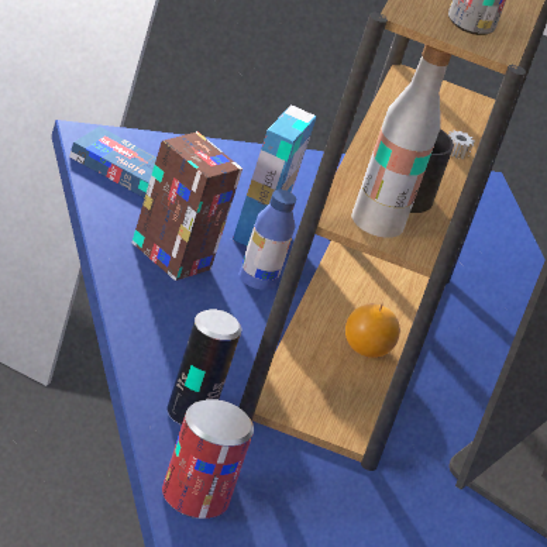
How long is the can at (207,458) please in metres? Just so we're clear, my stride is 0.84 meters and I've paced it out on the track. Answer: Approximately 0.12 meters.
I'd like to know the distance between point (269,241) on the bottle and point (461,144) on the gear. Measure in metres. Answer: Approximately 0.29 meters.
